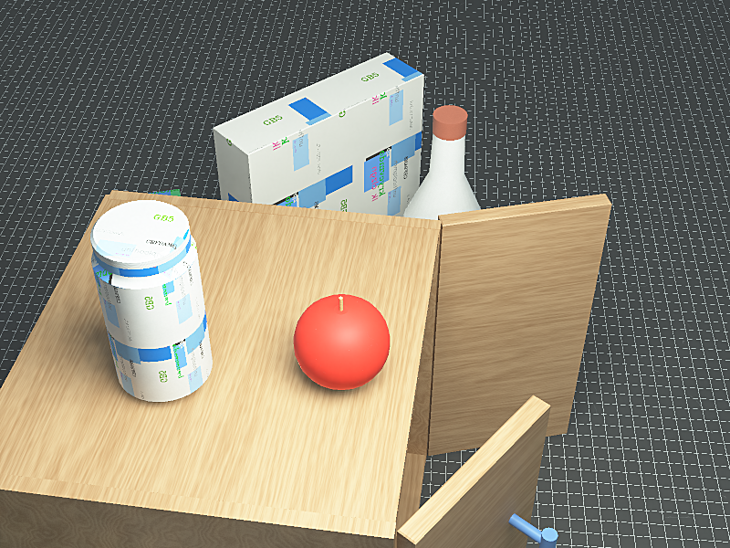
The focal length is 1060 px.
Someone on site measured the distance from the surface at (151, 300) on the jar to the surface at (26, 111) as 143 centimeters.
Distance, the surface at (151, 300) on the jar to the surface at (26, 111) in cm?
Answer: 143 cm.
